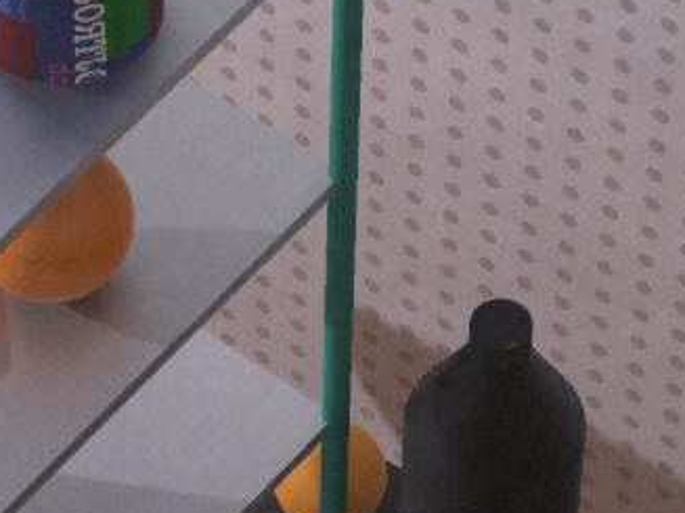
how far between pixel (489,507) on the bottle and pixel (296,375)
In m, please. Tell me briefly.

0.83m or so.

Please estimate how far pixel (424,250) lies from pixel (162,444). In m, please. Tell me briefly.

Roughly 0.62m.

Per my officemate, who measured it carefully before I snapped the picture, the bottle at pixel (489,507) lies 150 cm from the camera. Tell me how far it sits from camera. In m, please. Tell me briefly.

Depth: 1.5m.

